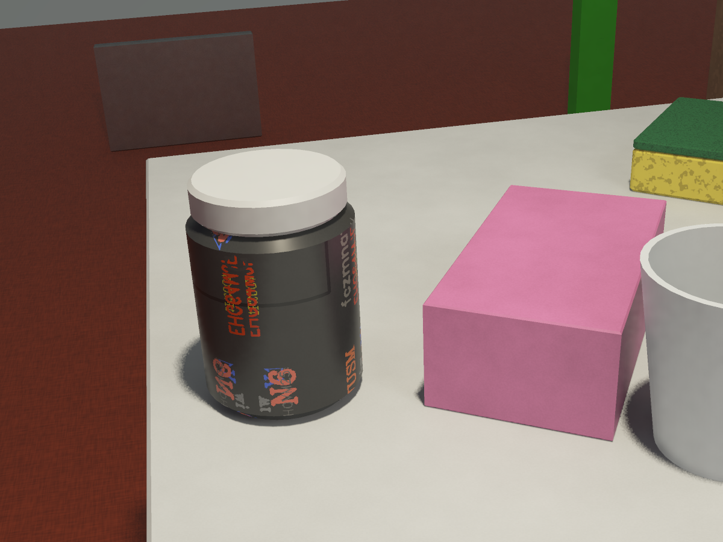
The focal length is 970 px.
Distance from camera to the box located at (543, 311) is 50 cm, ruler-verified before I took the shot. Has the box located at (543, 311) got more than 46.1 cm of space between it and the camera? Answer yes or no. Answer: yes
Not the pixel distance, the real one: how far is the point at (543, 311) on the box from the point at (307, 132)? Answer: 326.1 cm
